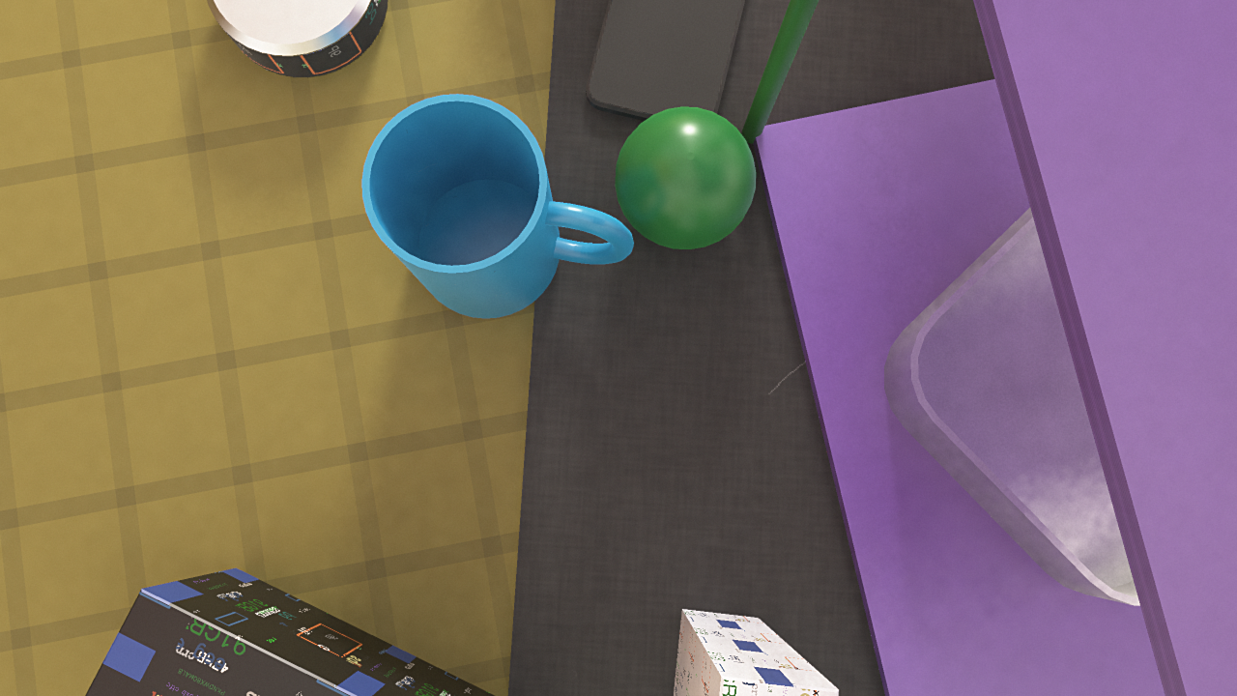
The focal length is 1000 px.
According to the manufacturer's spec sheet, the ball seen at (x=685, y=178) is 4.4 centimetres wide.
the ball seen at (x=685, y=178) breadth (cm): 4.4
